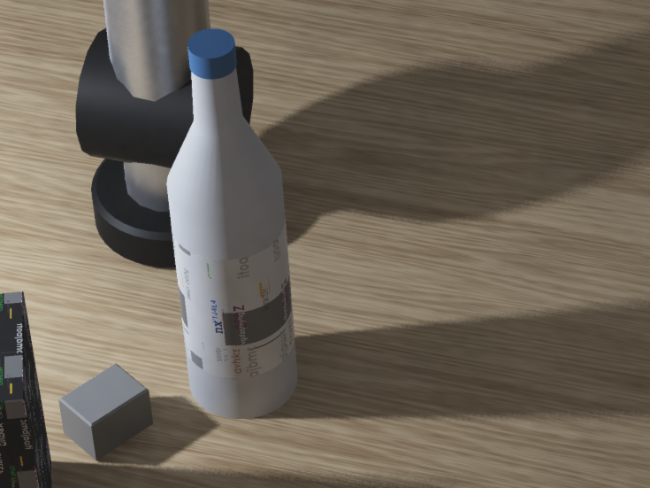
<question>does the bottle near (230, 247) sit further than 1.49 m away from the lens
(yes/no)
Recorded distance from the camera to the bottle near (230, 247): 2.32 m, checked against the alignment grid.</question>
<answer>Yes.</answer>
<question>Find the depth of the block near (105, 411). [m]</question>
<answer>2.41 m.</answer>
